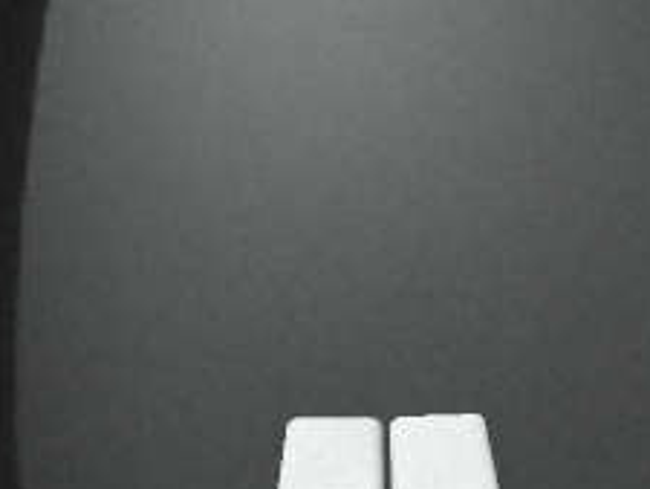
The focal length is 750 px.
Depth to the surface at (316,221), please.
roughly 6.7 inches

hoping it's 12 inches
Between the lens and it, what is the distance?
roughly 6.7 inches

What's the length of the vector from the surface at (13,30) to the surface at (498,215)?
roughly 5.5 inches

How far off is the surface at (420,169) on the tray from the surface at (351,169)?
roughly 0.6 inches

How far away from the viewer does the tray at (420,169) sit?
roughly 6.5 inches

